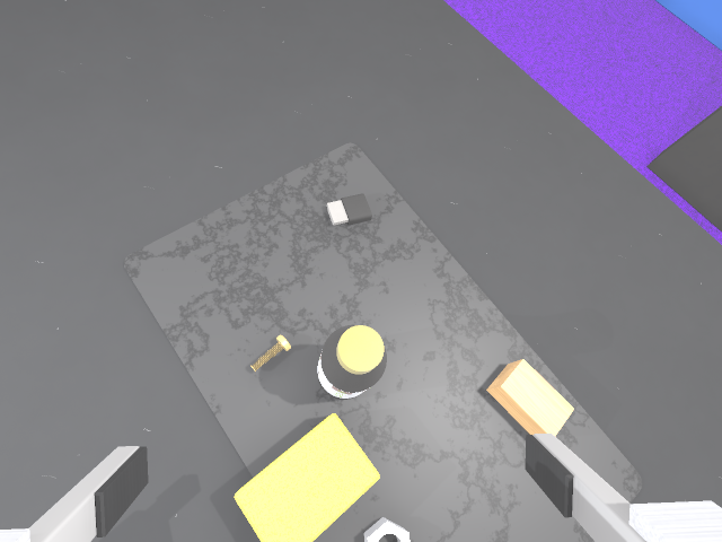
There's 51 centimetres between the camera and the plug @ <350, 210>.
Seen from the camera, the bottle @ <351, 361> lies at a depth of 31.9 centimetres.
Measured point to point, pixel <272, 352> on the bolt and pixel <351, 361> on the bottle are 14.5 centimetres apart.
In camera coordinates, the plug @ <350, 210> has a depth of 51 centimetres.
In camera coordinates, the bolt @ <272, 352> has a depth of 43.2 centimetres.
